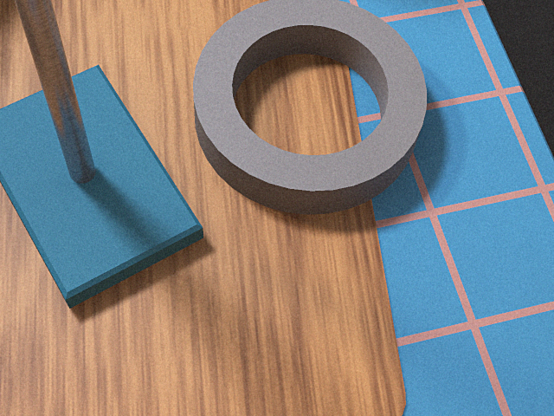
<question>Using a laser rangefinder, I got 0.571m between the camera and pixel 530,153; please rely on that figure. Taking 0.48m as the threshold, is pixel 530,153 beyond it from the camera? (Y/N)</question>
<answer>Y.</answer>
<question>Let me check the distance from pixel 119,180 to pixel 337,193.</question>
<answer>Around 0.127m.</answer>
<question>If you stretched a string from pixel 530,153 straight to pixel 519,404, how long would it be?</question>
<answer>Around 0.162m.</answer>
